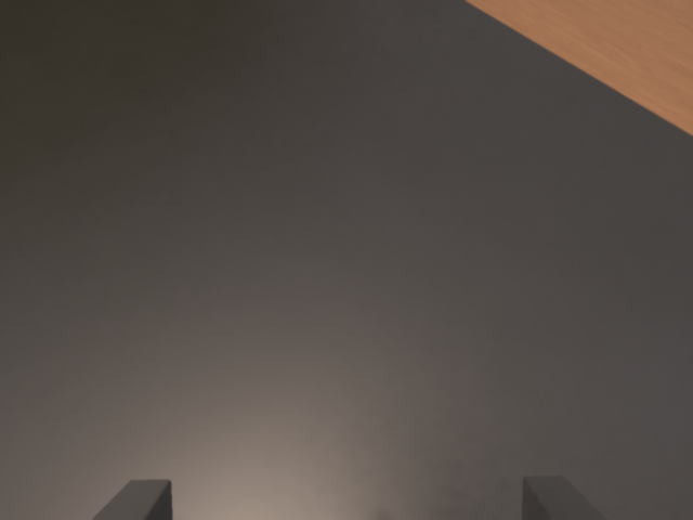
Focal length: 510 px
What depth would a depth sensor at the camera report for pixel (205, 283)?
42.6 cm.
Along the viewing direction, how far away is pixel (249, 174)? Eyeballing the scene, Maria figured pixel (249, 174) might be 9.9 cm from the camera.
48.5 cm.
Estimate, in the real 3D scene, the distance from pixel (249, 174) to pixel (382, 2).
29.6 cm.
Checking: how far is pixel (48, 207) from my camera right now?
47.7 cm.
